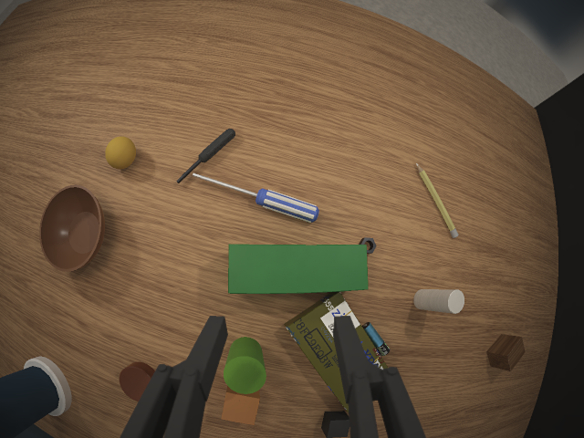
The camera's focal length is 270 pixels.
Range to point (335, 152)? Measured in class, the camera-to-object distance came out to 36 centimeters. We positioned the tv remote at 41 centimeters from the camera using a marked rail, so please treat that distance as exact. 36 centimeters
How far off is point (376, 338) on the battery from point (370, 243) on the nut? 12.4 centimeters
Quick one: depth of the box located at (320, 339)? 28.1 centimeters
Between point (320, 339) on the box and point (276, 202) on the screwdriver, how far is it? 16.8 centimeters
